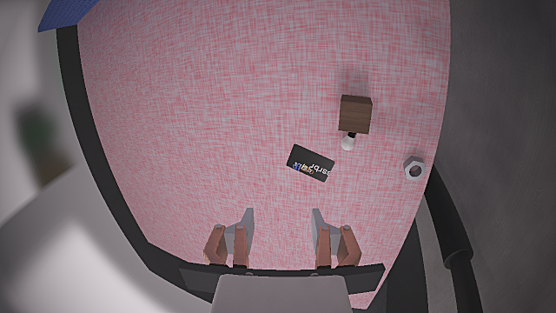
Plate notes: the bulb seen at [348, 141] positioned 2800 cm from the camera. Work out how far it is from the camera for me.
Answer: I think there's been a mix-up: it looks like 34.7 cm, not 2800 cm.
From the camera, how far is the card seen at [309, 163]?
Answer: I'd say 41.5 cm.
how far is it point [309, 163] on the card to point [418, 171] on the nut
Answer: About 21.1 cm.
